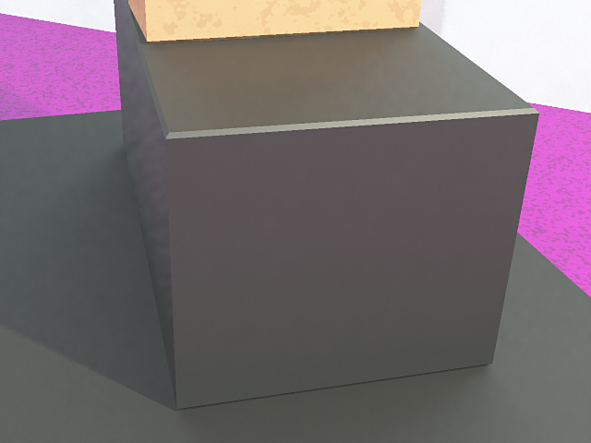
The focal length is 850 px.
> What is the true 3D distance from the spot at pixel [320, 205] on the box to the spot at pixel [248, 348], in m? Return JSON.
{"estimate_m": 0.034}
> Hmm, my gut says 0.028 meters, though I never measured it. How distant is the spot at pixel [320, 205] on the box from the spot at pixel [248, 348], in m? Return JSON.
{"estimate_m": 0.034}
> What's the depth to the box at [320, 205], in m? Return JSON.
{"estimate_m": 0.157}
